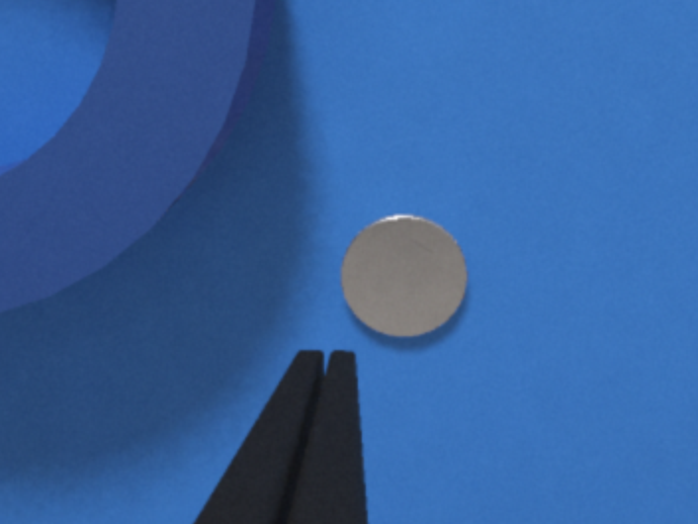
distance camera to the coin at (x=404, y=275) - 7 inches
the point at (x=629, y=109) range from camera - 7 inches
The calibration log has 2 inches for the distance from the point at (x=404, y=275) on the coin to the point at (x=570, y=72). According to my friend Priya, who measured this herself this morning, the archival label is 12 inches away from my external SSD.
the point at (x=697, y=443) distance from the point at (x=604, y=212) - 2 inches
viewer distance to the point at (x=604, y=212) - 8 inches
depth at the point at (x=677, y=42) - 7 inches
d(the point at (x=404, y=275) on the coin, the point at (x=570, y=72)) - 2 inches
